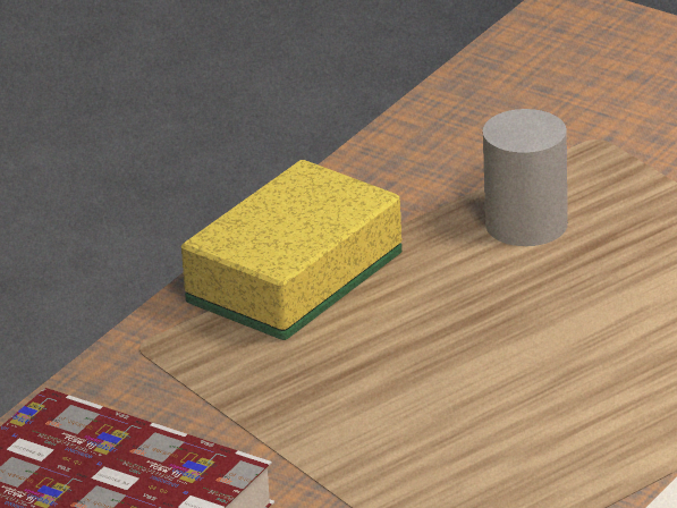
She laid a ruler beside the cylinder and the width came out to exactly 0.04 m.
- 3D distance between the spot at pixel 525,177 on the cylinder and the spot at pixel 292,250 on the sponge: 0.12 m.
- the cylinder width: 0.04 m.
